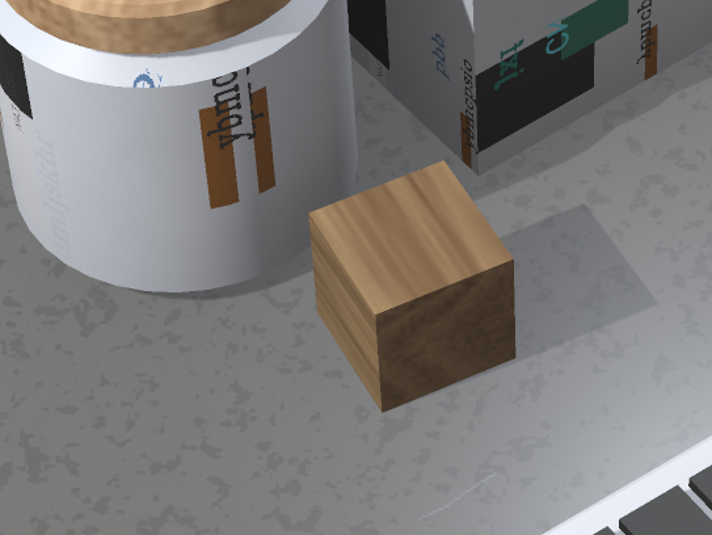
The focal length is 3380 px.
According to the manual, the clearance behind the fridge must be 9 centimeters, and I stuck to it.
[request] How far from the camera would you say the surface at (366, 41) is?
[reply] Maybe 84 centimeters.
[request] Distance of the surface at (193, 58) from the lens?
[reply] 74 centimeters from the camera.
